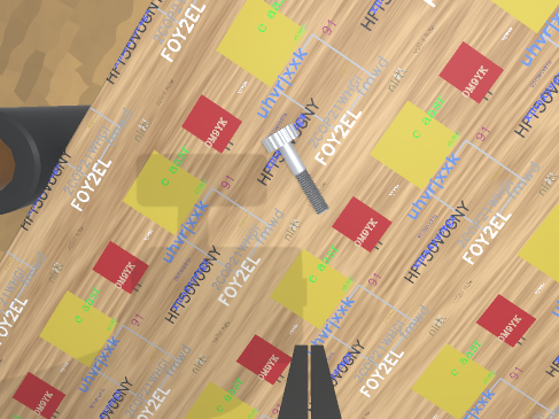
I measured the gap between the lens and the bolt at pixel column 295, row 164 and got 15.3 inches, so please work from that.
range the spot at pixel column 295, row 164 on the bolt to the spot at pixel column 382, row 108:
3.5 inches
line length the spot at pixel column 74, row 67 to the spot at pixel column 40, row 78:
4.1 inches
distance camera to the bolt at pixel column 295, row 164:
15.3 inches
